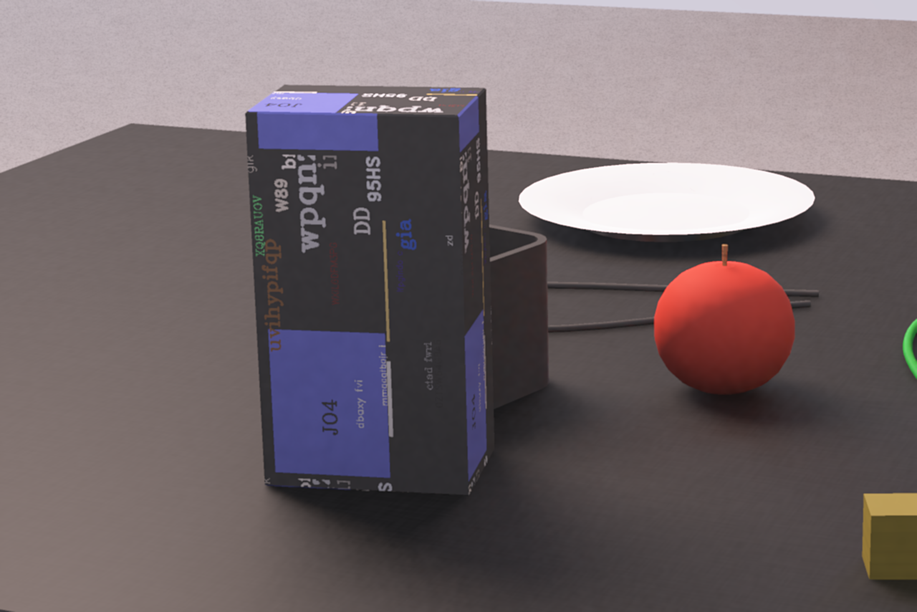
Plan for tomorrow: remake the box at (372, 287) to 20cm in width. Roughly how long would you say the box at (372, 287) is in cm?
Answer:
17.7
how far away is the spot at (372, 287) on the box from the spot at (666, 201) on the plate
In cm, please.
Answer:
53.1
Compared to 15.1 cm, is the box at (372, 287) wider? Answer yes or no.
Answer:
No.
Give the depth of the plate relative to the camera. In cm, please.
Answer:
150.4
